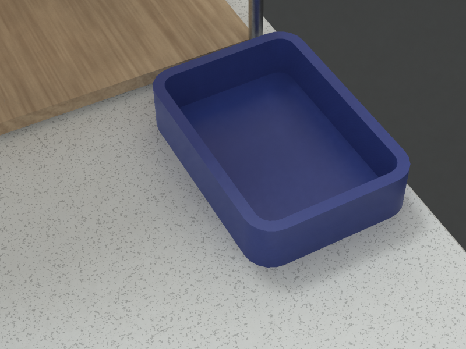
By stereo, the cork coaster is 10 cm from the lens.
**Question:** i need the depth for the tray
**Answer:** 56.6 cm.

